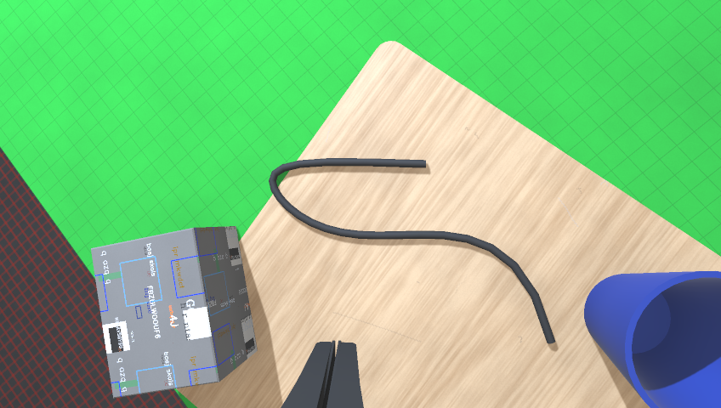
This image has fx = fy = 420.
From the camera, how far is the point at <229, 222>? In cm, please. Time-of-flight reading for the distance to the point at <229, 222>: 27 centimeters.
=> 27
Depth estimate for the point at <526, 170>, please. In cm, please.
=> 25
